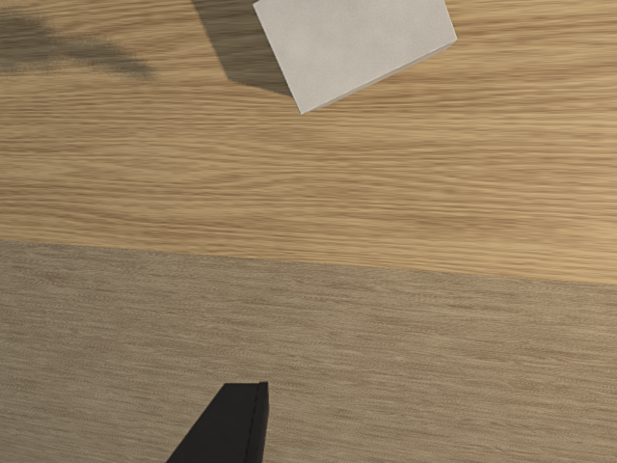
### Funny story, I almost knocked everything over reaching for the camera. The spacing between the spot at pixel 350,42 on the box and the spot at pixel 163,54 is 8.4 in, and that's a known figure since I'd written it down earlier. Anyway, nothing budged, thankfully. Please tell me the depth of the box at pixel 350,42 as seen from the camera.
11 in

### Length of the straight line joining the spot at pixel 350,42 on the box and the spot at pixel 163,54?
8.4 in

